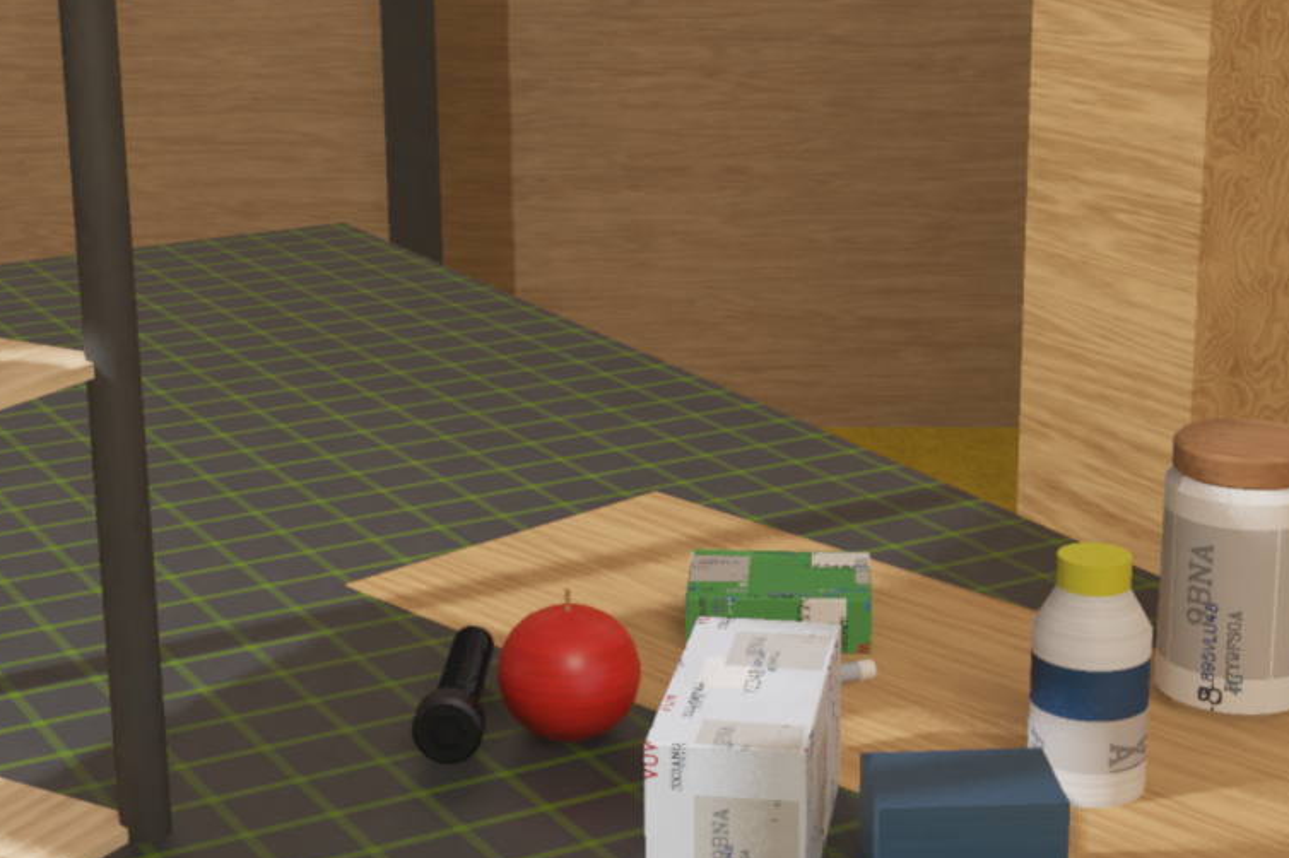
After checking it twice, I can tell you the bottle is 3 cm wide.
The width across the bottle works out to 3 cm.
